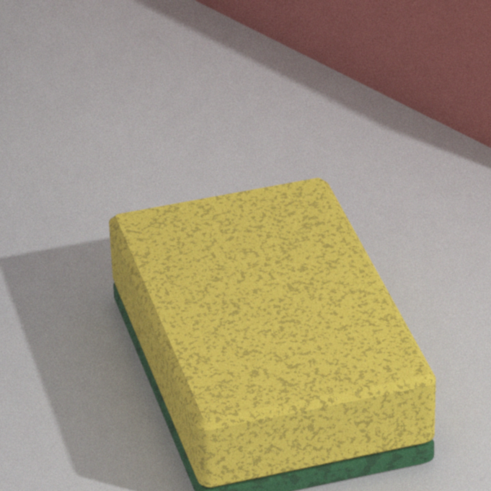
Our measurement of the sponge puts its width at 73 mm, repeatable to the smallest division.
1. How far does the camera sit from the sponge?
689 mm from the camera.
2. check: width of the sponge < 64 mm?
no
